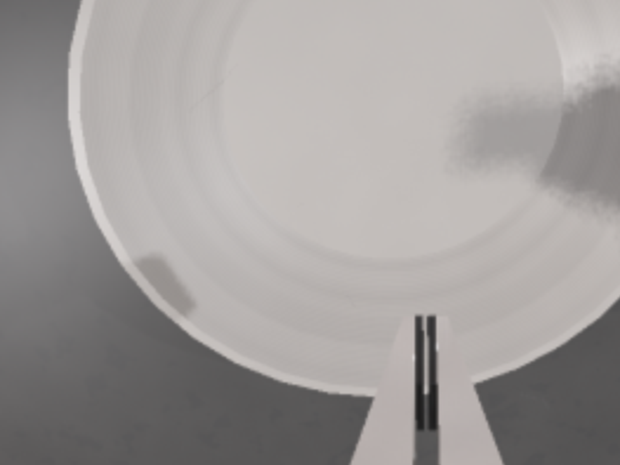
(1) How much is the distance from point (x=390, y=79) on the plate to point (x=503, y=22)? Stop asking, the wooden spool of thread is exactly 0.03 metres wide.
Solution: approx. 0.031 metres
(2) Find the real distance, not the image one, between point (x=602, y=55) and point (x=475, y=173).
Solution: approx. 0.045 metres
